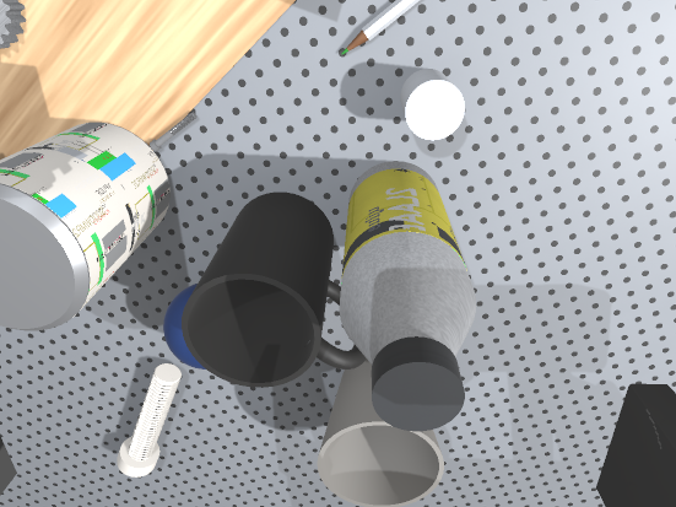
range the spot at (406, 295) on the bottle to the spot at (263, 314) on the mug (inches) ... 5
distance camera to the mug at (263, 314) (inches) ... 12
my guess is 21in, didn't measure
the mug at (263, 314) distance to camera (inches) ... 12
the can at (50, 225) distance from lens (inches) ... 8
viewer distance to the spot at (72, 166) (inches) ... 9
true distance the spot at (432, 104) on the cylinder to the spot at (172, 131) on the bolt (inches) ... 6
